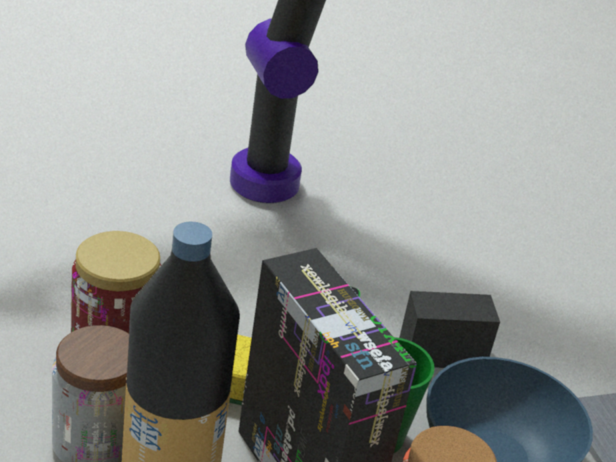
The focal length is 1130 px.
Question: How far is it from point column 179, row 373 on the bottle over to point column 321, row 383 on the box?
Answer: 12.9 centimetres

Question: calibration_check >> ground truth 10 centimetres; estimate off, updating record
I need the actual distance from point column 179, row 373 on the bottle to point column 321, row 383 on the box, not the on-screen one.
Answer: 10 centimetres

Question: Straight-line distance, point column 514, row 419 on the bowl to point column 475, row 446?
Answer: 18.1 centimetres

